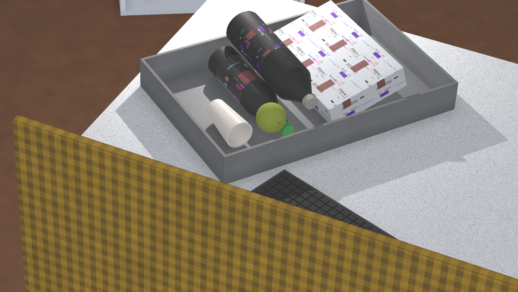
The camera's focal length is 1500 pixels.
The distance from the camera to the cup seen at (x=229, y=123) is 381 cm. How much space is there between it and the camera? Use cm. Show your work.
Distance ≈ 381.0 cm, as given
There's nothing to calculate: the depth is 381.0 cm.
